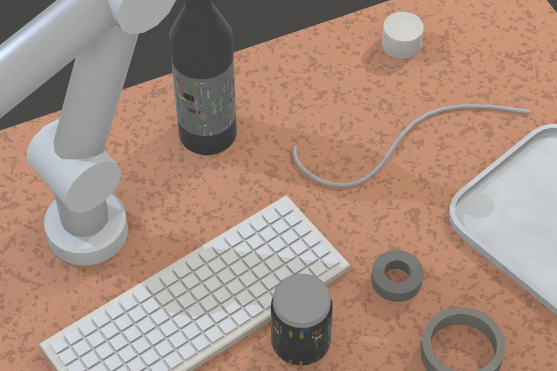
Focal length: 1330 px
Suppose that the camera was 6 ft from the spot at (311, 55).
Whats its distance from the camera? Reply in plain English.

The camera depth at the spot at (311, 55) is 6 ft.

